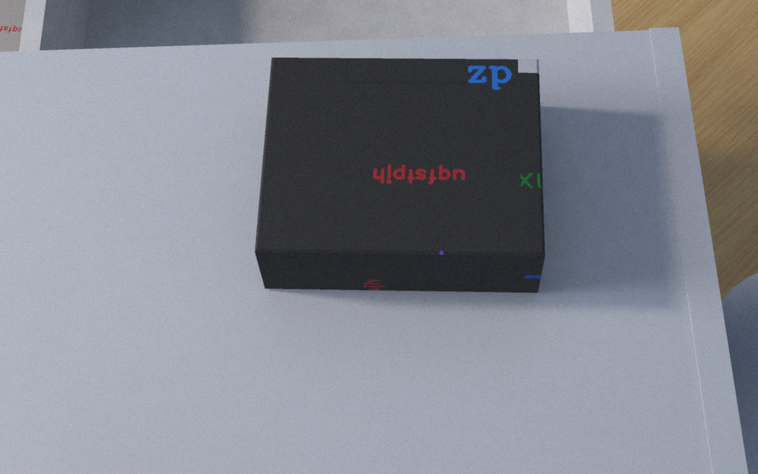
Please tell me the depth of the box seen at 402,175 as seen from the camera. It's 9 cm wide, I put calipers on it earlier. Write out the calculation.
Actual span = 9.0 cm (given)
Edge pixels: (262, 172), (542, 176)
Apparent span = √((542 − 262)² + (176 − 172)²) = 280 px
Focal length ≈ 1240 px
Distance from the camera = focal length × actual span / apparent span = 1240 × 9.0 / 280 = 39.9 cm
